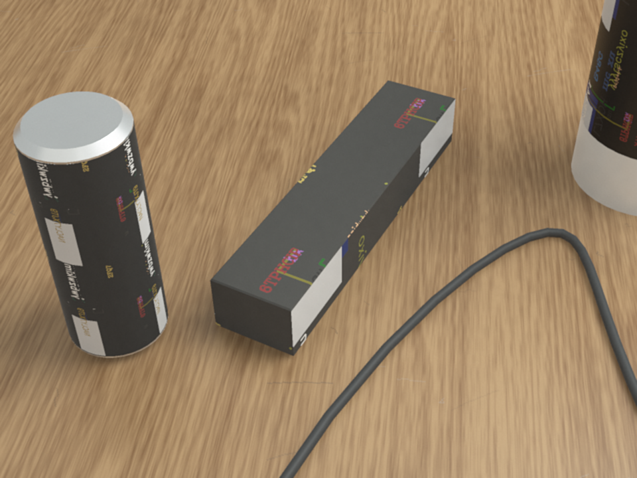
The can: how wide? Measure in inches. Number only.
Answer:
2
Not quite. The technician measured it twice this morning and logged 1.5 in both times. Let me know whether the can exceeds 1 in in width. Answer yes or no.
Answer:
Yes.
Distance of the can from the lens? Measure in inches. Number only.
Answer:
12.3
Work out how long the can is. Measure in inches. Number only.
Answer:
4
